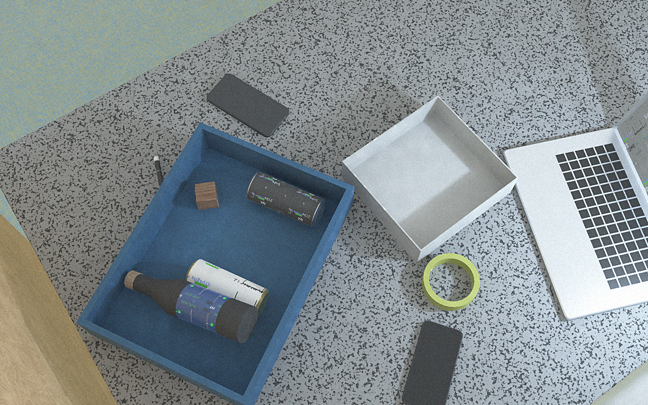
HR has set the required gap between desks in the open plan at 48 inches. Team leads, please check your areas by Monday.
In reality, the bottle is 2 inches wide.
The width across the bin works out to 9 inches.
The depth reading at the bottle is 44 inches.
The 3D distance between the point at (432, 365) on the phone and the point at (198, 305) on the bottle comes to 15 inches.
